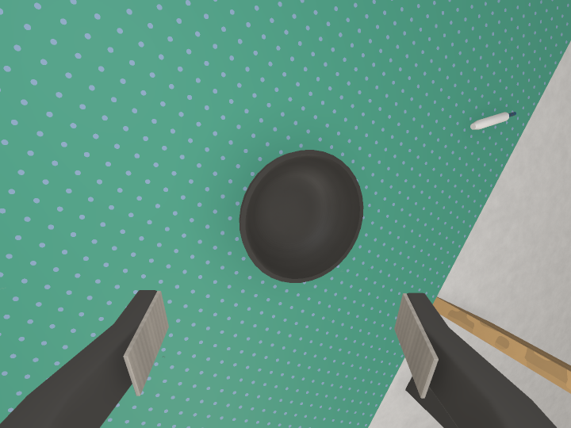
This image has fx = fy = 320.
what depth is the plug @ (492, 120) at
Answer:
around 28.7 cm
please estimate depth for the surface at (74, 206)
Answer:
around 18.1 cm
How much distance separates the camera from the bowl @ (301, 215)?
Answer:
around 23.6 cm
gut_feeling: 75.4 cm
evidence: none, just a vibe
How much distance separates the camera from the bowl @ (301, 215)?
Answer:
around 23.6 cm
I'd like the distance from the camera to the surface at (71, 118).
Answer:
around 17.1 cm
